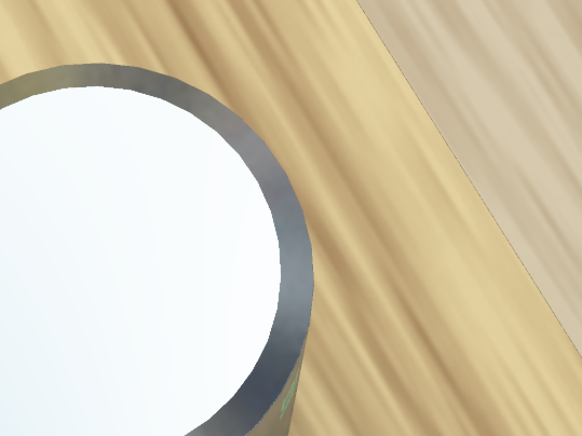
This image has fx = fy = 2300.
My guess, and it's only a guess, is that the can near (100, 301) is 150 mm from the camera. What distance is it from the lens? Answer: The z-distance from the camera to the can near (100, 301) is 270 mm.
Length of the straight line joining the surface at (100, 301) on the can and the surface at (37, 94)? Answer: Between the surface at (100, 301) on the can and the surface at (37, 94), the distance is 26 mm.
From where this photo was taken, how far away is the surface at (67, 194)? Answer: The distance from the camera to the surface at (67, 194) is 273 mm.
